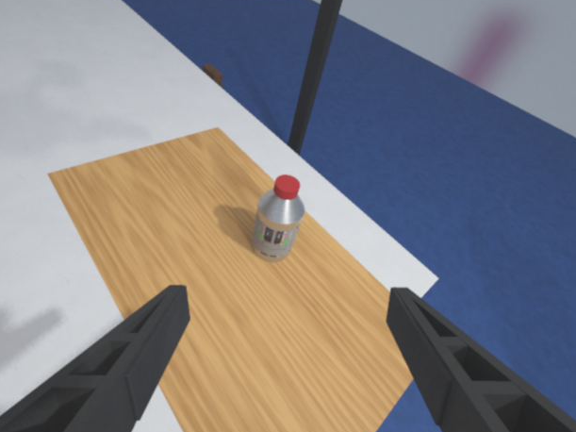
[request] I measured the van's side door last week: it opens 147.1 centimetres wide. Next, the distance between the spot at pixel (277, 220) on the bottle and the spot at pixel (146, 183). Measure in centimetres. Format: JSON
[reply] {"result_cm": 25.4}
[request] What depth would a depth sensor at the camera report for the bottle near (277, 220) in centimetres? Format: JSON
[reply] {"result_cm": 34}
